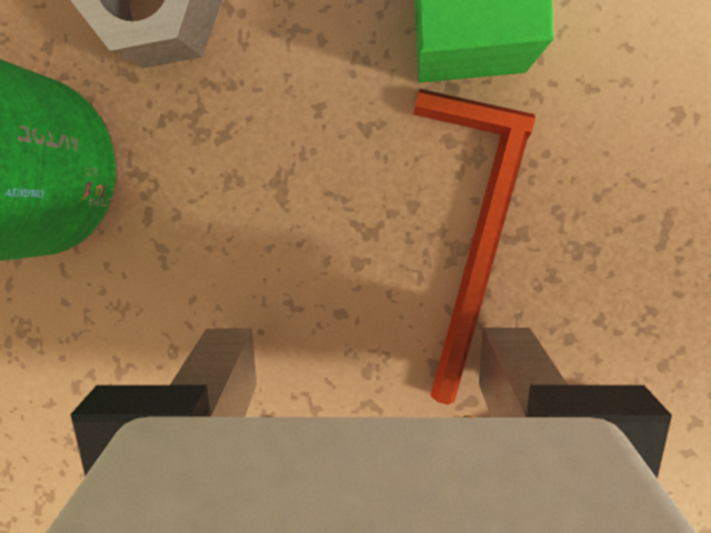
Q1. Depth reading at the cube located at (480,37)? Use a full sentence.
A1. Measured from the camera, the cube located at (480,37) is 4 inches away.

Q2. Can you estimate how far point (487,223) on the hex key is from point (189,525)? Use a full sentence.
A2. Between point (487,223) on the hex key and point (189,525), the distance is 4 inches.

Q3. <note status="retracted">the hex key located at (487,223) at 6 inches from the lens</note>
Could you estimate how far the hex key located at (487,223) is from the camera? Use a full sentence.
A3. The z-distance from the camera to the hex key located at (487,223) is 5 inches.

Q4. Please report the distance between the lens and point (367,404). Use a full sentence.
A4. Point (367,404) has a depth from the camera of 6 inches.

